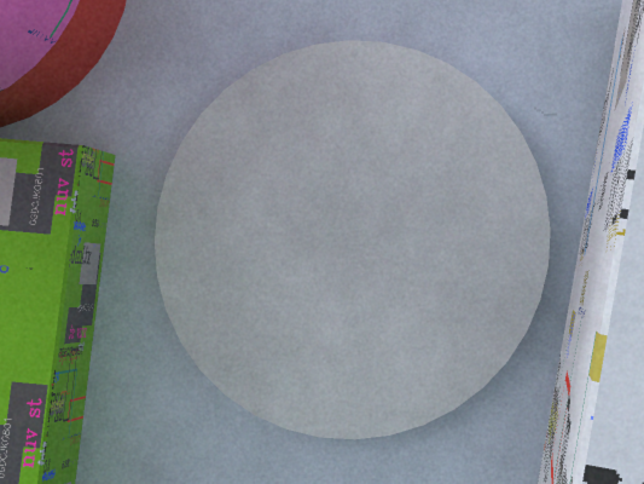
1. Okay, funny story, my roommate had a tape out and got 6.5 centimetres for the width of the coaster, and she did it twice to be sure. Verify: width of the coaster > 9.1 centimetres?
no
